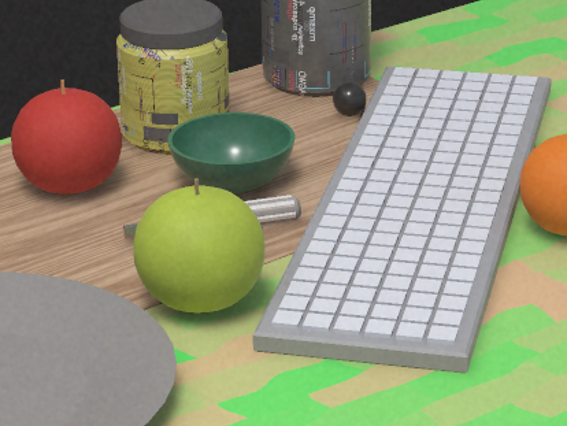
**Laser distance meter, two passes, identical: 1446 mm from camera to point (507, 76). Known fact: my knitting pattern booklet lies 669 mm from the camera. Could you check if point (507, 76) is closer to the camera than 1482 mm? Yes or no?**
Yes.

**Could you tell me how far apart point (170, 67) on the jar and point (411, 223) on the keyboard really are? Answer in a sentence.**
As the crow flies, point (170, 67) on the jar to point (411, 223) on the keyboard is 210 mm.

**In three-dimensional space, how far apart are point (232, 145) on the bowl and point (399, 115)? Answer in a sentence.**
The straight-line distance between point (232, 145) on the bowl and point (399, 115) is 121 mm.

